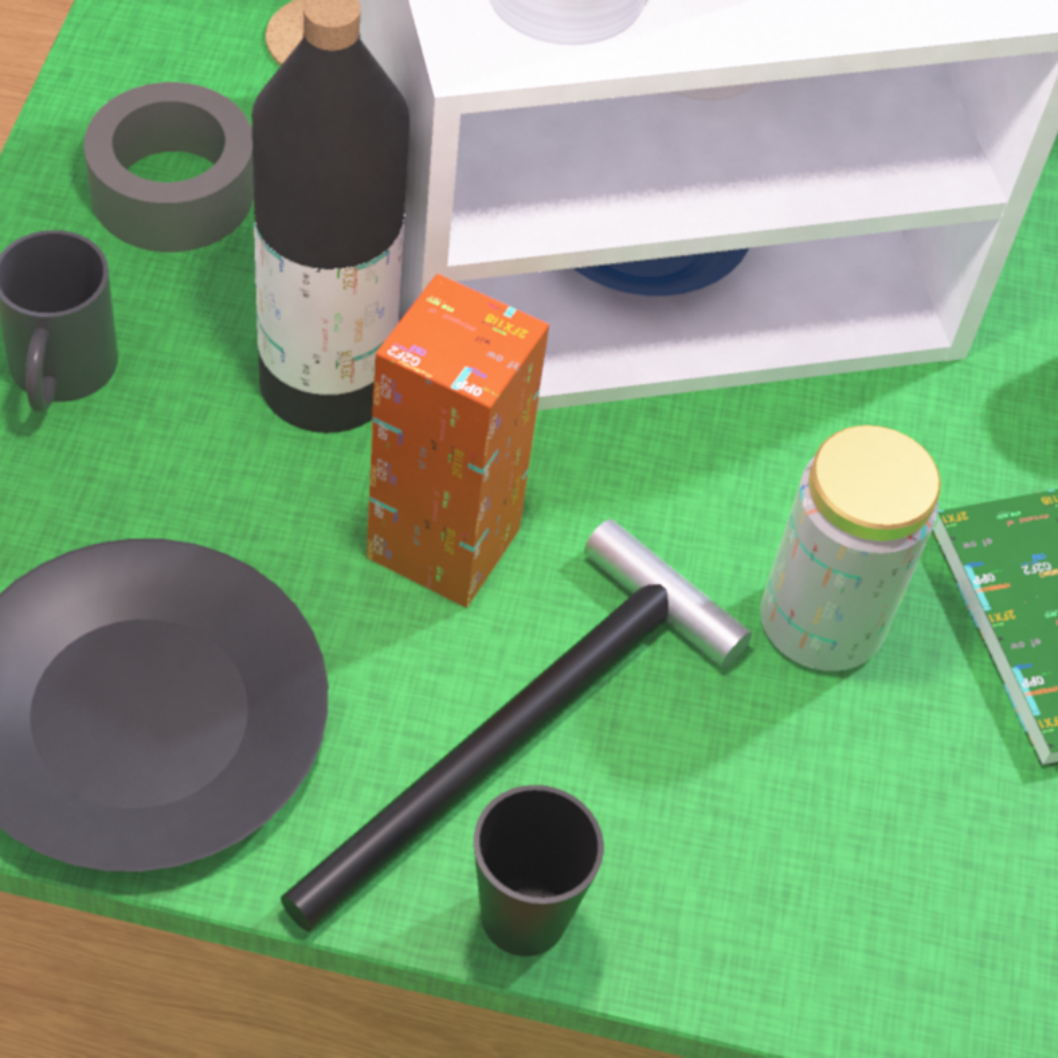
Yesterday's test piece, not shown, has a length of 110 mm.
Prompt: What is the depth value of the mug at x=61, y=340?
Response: approximately 1295 mm

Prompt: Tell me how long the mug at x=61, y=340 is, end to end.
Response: approximately 108 mm

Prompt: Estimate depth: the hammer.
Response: approximately 1193 mm

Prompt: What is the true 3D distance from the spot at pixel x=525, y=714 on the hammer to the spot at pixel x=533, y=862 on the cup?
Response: approximately 90 mm

